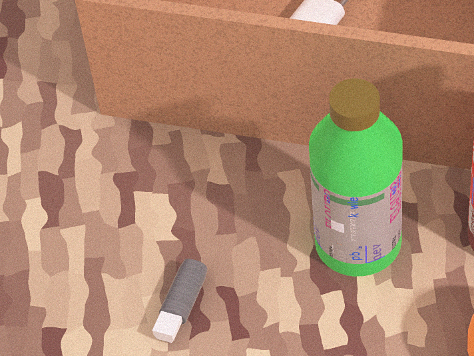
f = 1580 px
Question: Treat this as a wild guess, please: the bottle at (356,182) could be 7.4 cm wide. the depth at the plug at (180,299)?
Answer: 99.9 cm

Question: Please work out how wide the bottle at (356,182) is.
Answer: 5.6 cm

